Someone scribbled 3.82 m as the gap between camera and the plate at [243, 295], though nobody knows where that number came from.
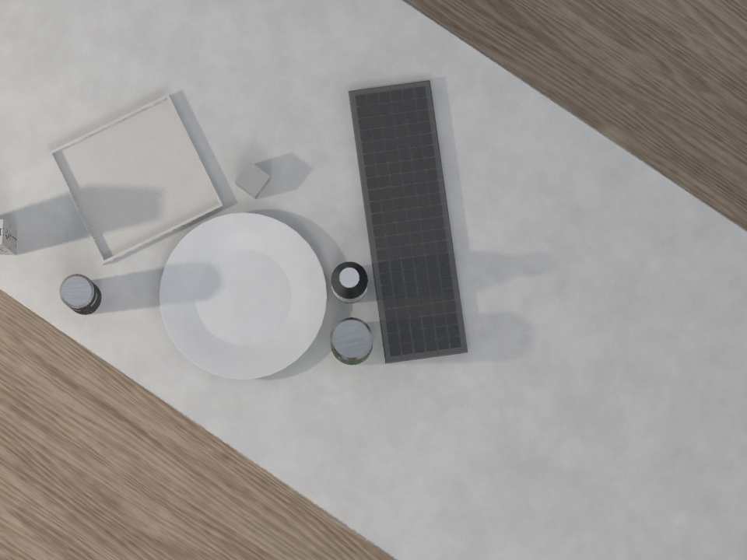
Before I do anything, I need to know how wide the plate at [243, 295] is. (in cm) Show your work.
Depth ≈ 451.3 cm
Opposite edges: (184, 237), (301, 354)
Apparent size = √((301 − 184)² + (354 − 237)²) = 165 px
Focal length ≈ 2890 px
Actual size = depth × apparent size ÷ focal length = 451.3 × 165 ÷ 2890 = 25.8 cm
